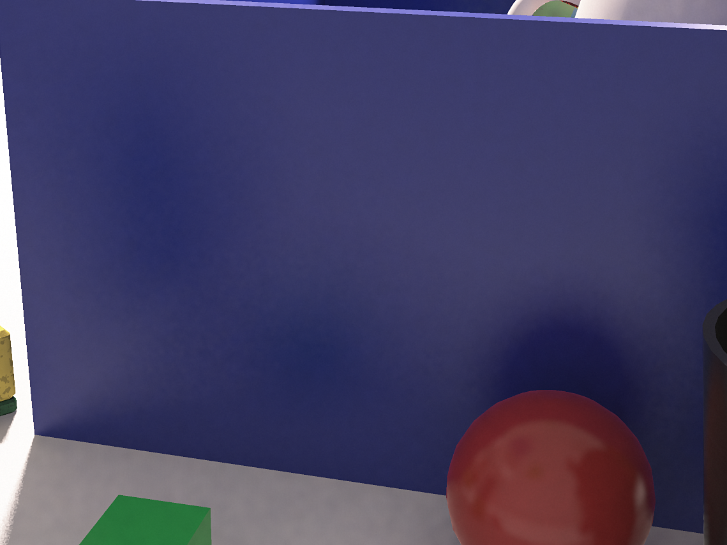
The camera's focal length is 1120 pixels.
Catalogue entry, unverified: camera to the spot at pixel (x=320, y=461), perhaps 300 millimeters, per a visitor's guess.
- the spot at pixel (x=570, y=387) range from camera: 378 millimeters
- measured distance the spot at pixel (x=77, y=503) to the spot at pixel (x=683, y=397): 212 millimeters
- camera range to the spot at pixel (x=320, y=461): 411 millimeters
